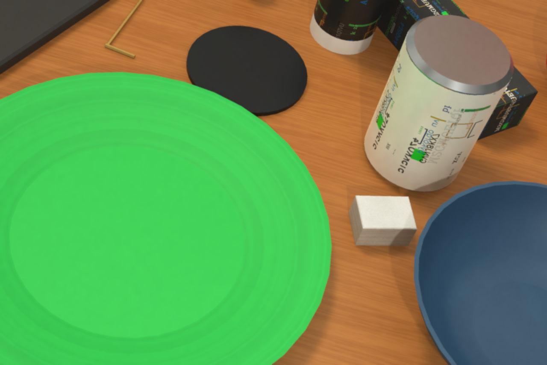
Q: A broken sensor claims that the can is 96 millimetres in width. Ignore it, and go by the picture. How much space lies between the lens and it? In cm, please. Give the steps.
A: True size ≈ 7.2 cm
Edges: (389, 77), (482, 129)
Size in the image = √((482 - 389)² + (129 - 77)²) = 107 px
Focal length ≈ 910 px
Depth = focal length · true size / size in the image = 910 · 7.2 / 107 = 61.2 cm
